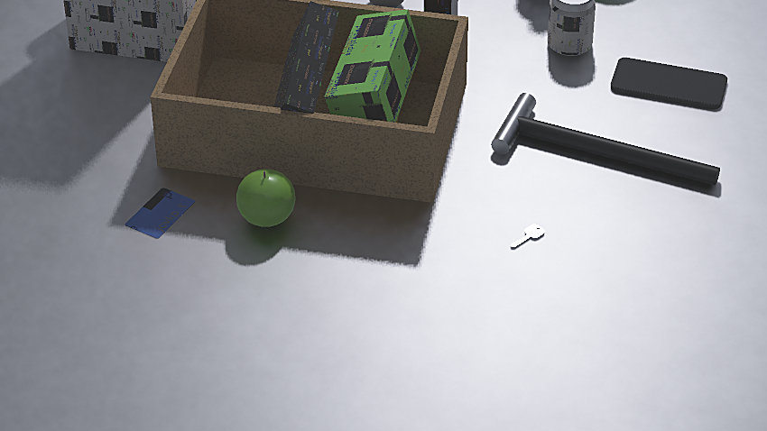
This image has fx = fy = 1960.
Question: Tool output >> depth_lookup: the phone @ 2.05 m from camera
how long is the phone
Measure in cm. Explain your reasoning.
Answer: Distance from the camera = 205.0 cm (as stated)
Edge pixels: (614, 73), (724, 92)
Size in the image = √((724 − 614)² + (92 − 73)²) = 112 px
True size = distance from the camera × size in the image ÷ focal length = 205.0 × 112 ÷ 1960 = 11.7 cm
